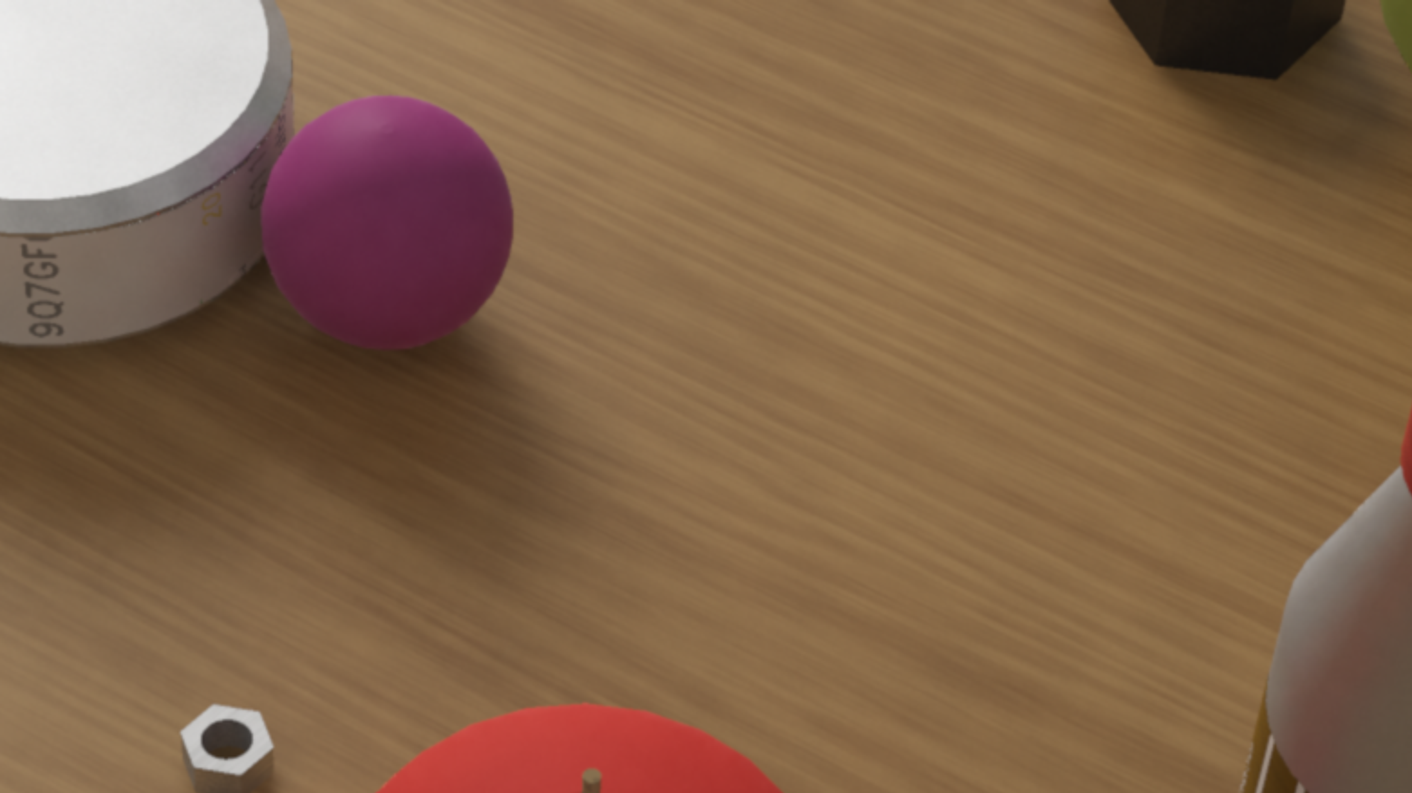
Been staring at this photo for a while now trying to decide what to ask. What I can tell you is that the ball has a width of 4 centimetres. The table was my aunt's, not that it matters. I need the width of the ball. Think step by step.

True size = 4.0 cm, as given
There's nothing to calculate: the width is 4.0 cm.
